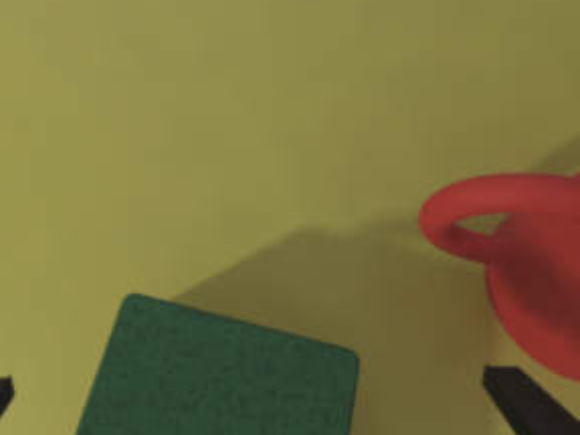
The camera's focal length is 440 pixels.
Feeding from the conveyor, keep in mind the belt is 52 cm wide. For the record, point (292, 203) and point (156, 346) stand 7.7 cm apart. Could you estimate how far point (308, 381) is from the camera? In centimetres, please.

12.3

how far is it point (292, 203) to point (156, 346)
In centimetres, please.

7.7

